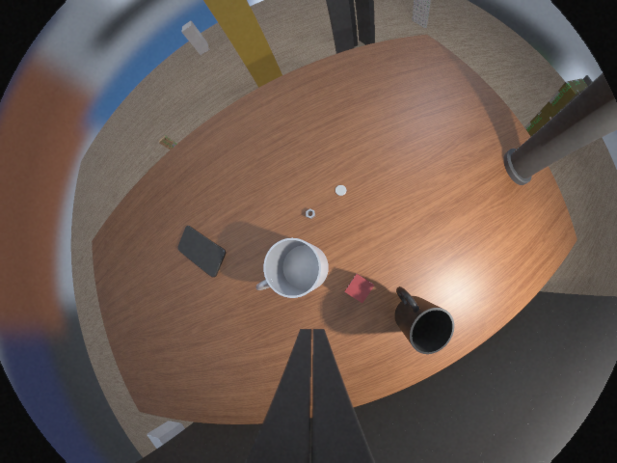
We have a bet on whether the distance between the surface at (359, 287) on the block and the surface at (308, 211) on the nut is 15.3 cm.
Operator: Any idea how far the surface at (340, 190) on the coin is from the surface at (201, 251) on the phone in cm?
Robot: approximately 32.8 cm
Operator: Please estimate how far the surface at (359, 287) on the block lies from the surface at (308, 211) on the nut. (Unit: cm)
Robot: approximately 16.6 cm
